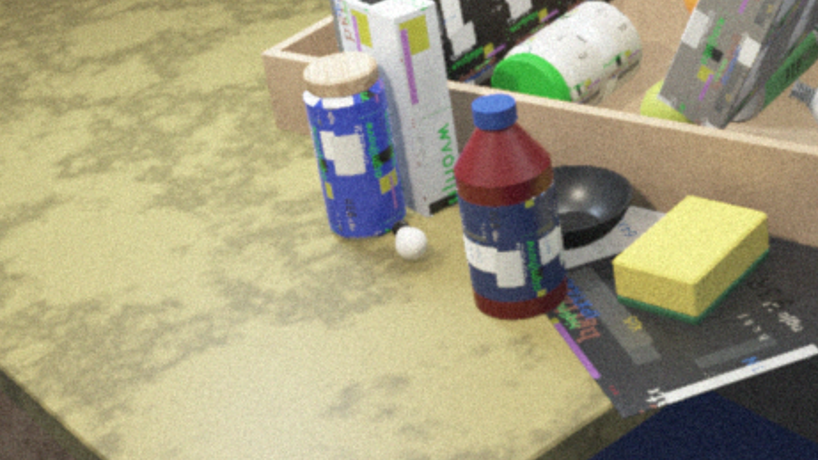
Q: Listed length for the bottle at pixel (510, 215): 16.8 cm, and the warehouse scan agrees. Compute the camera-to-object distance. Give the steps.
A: Physical size = 16.8 cm, as given
Edges: (493, 94), (523, 319)
Size in pixels = sqrt((523 - 493)^2 + (319 - 94)^2) = 227 px
Focal length: about 1520 px
Distance from the camera = focal length * physical size / size in pixels = 1520 * 16.8 / 227 = 112.5 cm
